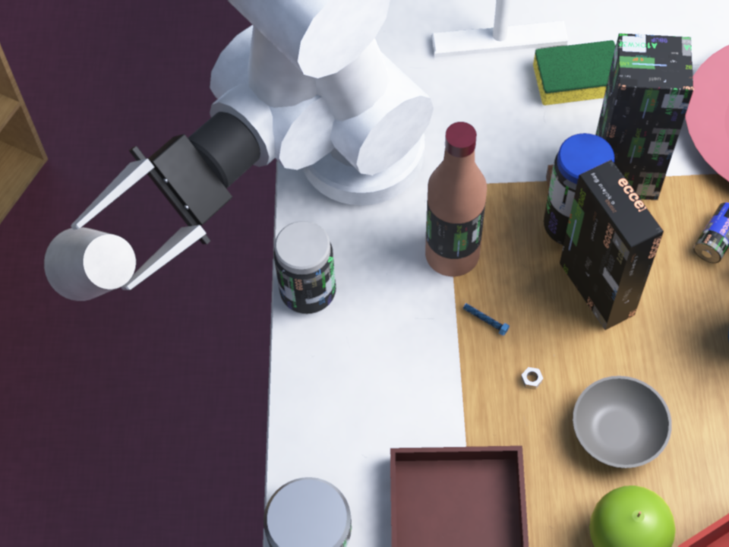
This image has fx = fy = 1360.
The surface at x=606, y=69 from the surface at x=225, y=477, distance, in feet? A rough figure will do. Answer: 3
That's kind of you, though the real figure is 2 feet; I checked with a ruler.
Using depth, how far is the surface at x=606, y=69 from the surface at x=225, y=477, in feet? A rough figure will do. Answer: 2
